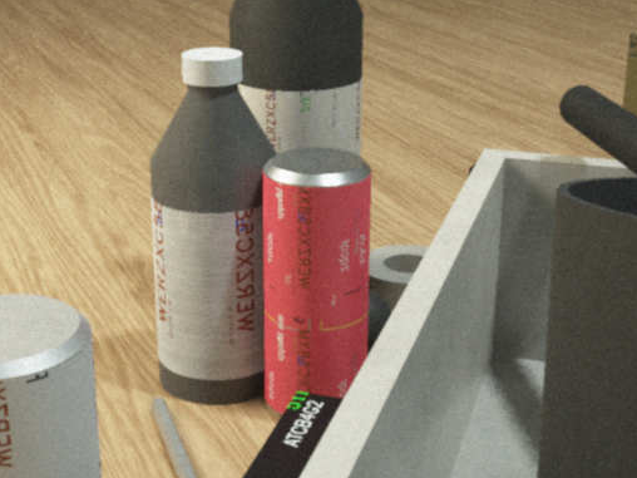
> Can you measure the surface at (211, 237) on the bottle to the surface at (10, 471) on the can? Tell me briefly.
I get 200 mm.
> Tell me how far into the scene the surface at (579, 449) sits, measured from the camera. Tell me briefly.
The camera is 328 mm from the surface at (579, 449).
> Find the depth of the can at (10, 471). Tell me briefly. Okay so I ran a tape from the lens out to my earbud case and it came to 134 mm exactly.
Looks like 395 mm.
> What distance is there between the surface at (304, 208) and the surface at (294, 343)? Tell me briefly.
71 mm or so.
